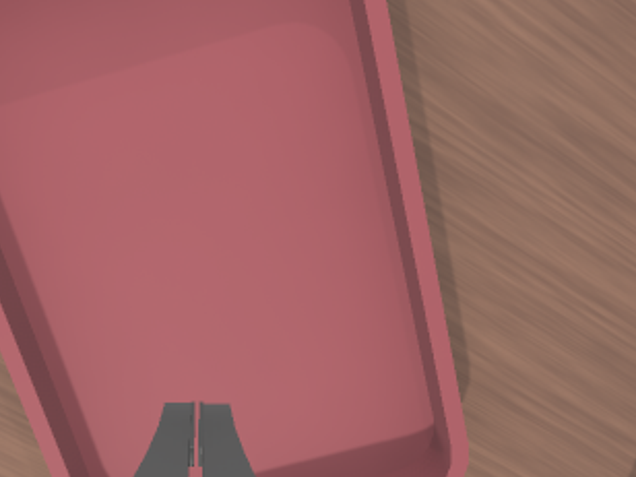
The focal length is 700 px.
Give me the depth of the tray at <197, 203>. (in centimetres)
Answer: approx. 21.9 cm
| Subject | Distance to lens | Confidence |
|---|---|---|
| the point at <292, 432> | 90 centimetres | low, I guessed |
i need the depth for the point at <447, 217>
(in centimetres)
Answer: approx. 23.9 cm
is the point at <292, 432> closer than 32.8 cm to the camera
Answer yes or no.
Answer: yes
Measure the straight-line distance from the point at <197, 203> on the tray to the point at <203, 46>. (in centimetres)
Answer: approx. 4.8 cm
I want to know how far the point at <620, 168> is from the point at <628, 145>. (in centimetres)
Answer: approx. 0.7 cm
